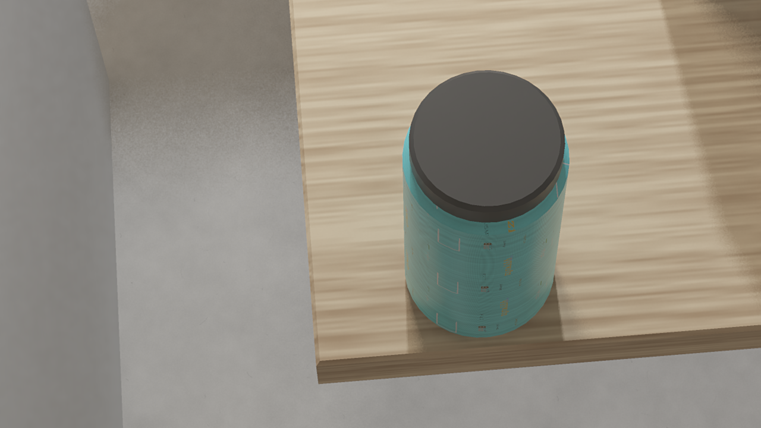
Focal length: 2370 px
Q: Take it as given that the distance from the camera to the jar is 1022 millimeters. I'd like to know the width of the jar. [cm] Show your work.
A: Depth = 102.2 cm (as stated)
Endpoints: (403, 203), (563, 203)
Apparent size = 563 - 403 = 160 px
True size = depth · apparent size / focal length = 102.2 · 160 / 2370 = 6.9 cm
